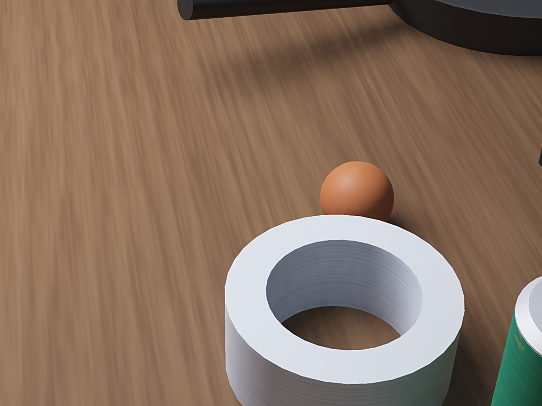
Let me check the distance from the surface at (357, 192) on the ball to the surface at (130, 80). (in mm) A string stretched from the surface at (357, 192) on the ball to the surface at (130, 80) would measure 225 millimetres.
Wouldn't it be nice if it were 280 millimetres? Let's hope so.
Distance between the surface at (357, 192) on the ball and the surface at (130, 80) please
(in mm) Between the surface at (357, 192) on the ball and the surface at (130, 80), the distance is 225 millimetres.
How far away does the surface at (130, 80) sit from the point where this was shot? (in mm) In camera coordinates, the surface at (130, 80) has a depth of 723 millimetres.
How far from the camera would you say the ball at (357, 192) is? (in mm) Relative to the camera, the ball at (357, 192) sits at a depth of 573 millimetres.
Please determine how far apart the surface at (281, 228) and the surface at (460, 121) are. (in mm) The surface at (281, 228) and the surface at (460, 121) are 215 millimetres apart.
